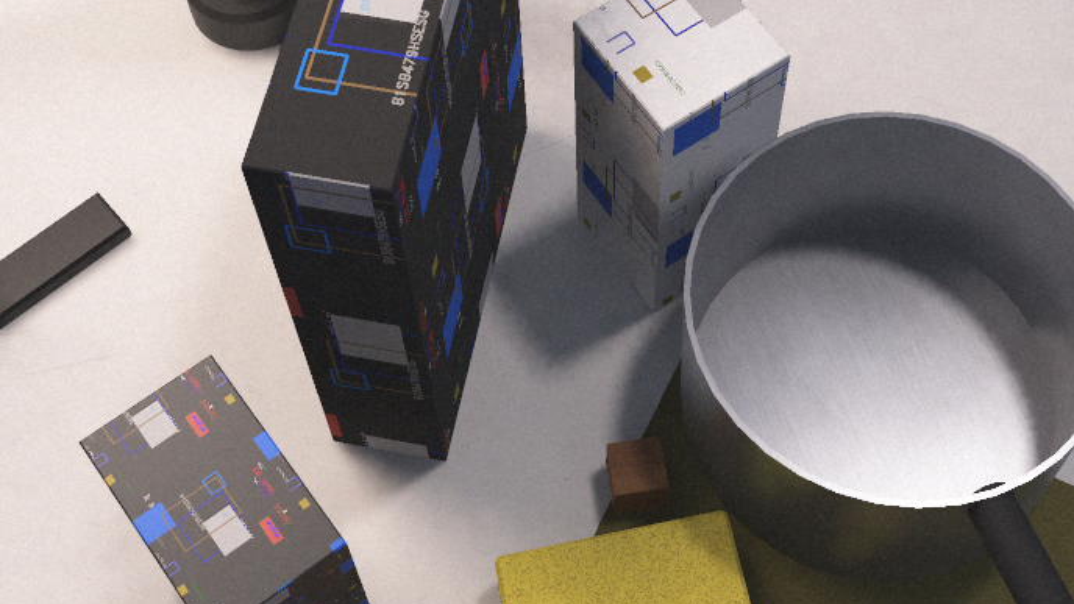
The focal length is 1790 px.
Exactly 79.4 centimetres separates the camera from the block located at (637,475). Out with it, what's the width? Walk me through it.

Depth ≈ 79.4 cm, as given
Opposite edges: (610, 479), (665, 470)
Size in pixels = √((665 − 610)² + (479 − 470)²) = 56 px
Actual size = depth × size in pixels / focal length = 79.4 × 56 / 1790 = 2.5 cm
